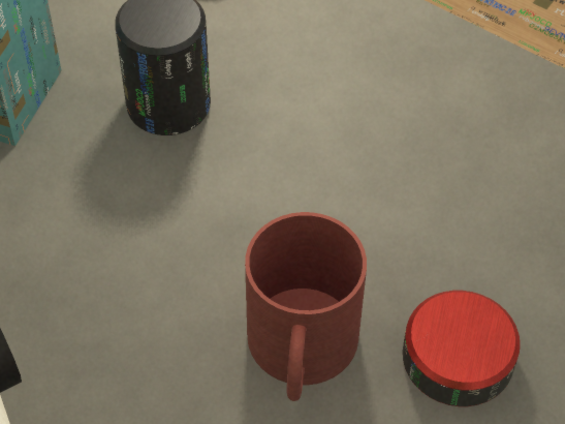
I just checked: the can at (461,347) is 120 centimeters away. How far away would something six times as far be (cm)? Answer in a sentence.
That would be 720 centimeters.

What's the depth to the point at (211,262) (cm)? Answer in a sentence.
The point at (211,262) has a depth from the camera of 130.5 centimeters.

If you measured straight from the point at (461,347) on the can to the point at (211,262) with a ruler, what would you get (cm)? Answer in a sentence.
Measured point to point, the point at (461,347) on the can and the point at (211,262) are 27.1 centimeters apart.

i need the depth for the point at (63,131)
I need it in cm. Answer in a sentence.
Measured from the camera, the point at (63,131) is 140.2 centimeters away.

